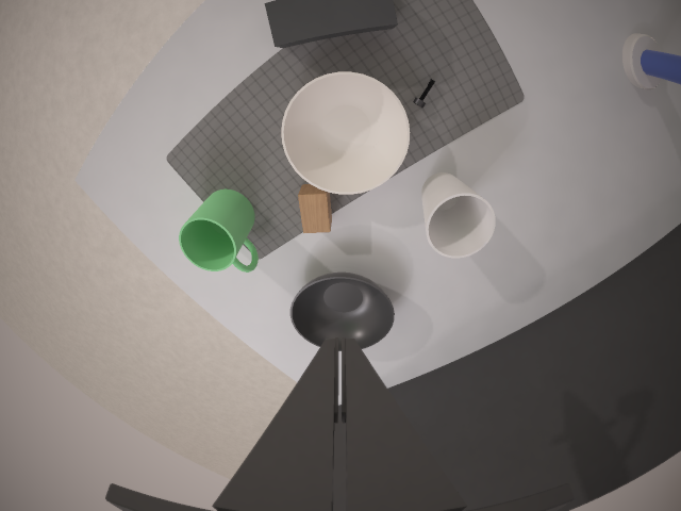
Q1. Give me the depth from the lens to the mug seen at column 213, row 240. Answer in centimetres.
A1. 47.8 cm.

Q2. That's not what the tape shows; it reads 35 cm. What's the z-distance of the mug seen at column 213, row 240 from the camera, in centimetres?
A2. 35 cm.

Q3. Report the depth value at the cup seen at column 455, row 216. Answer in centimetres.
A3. 32.1 cm.

